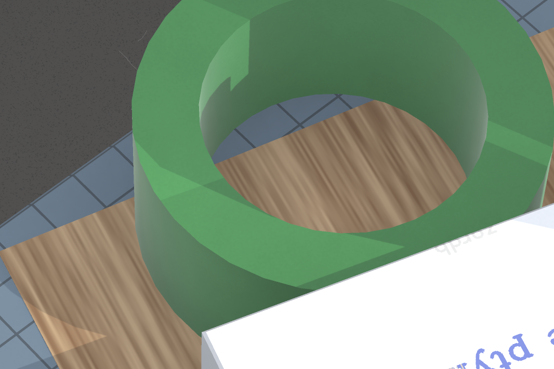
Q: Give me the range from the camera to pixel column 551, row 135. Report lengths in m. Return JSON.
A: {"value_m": 0.776}
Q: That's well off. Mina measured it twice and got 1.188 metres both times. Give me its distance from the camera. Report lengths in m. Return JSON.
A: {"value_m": 1.188}
